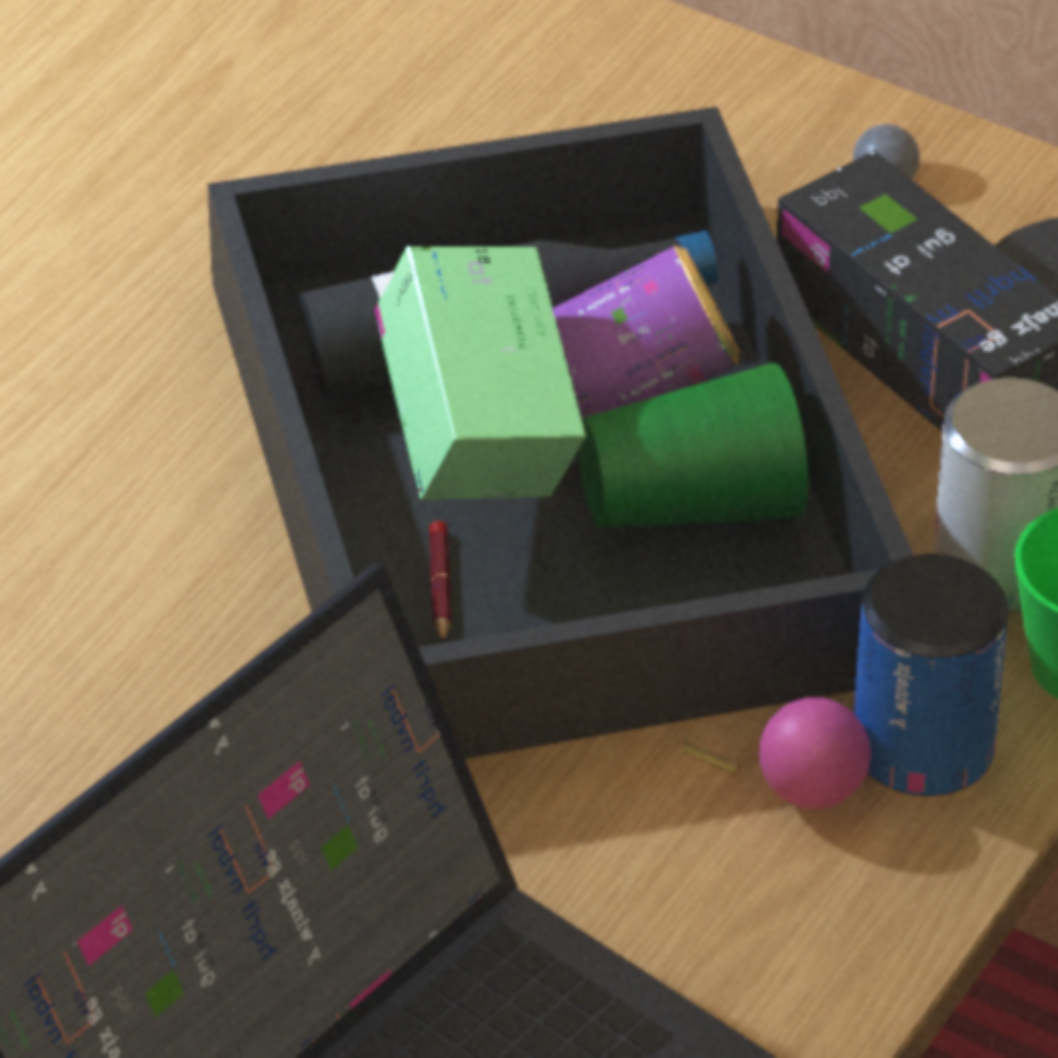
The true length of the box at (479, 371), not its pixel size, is 0.14m.
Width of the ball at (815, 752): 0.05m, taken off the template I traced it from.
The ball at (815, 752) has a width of 0.05m.
